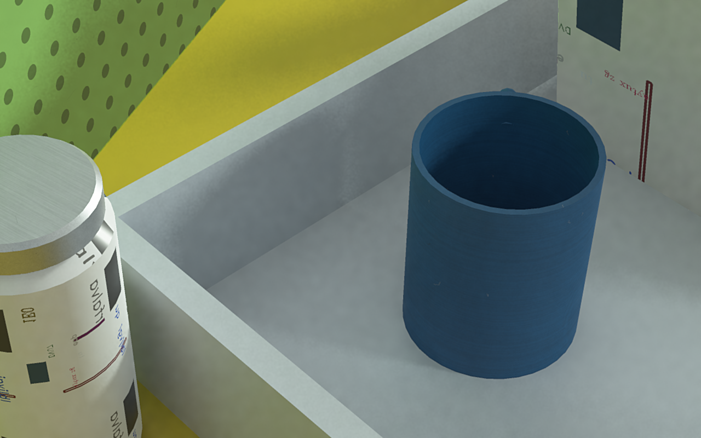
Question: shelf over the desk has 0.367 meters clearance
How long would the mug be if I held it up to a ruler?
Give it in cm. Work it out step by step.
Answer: Depth ≈ 61.2 cm
Opposite edges: (469, 376), (520, 92)
Size in pixels = √((520 − 469)² + (376 − 92)²) = 289 px
Focal length ≈ 1400 px
Actual size = depth × size in pixels / focal length = 61.2 × 289 / 1400 = 12.6 cm
